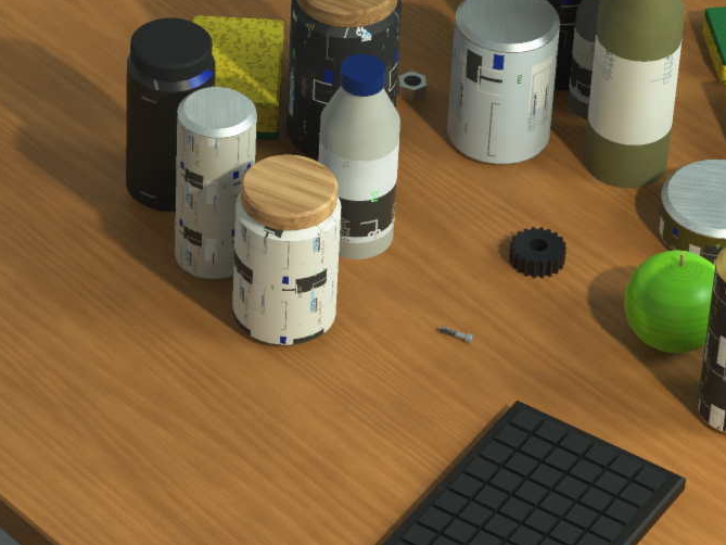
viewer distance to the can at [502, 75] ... 2.93 m
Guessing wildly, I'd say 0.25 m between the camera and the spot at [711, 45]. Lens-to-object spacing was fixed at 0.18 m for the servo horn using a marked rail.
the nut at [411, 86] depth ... 3.04 m
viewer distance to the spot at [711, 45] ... 3.09 m
